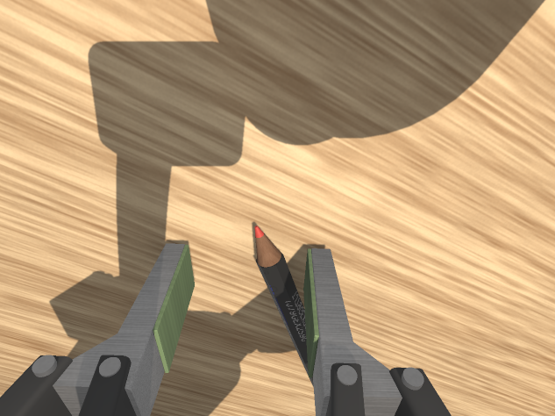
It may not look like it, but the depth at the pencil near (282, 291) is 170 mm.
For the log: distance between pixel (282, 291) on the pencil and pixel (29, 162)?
128 mm
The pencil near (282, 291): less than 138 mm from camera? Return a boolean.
false
